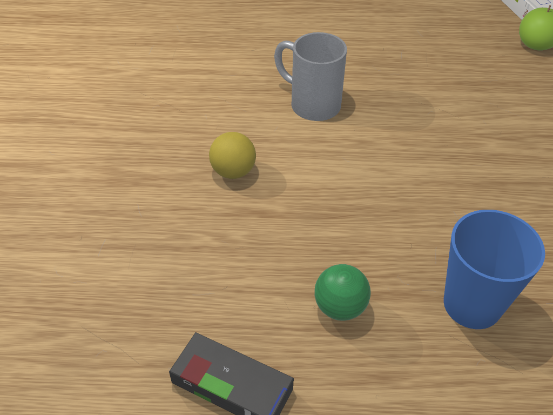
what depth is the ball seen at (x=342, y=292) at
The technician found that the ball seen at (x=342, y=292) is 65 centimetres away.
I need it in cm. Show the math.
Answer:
Distance = 65.0 cm (as stated)
So the depth is 65.0 cm.
